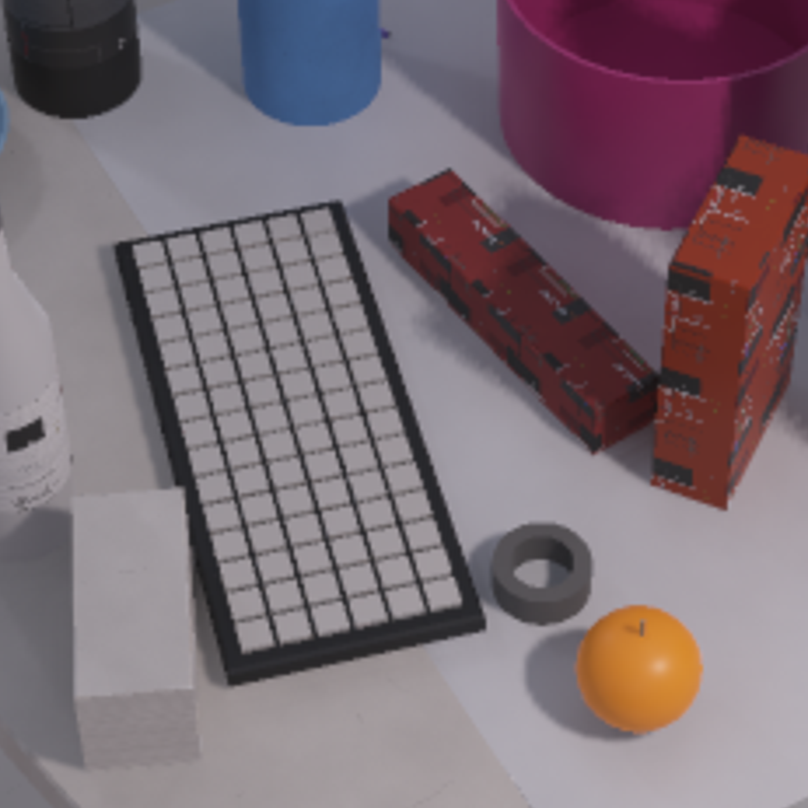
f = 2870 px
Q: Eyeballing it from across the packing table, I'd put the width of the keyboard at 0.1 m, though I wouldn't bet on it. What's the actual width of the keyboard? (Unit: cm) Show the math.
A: Depth: about 149.0 cm
Opposite edges: (171, 470), (411, 407)
Span in the image = sqrt((411 - 171)^2 + (470 - 407)^2) = 248 px
True span = depth * span in the image / focal length = 149.0 * 248 / 2870 = 12.9 cm
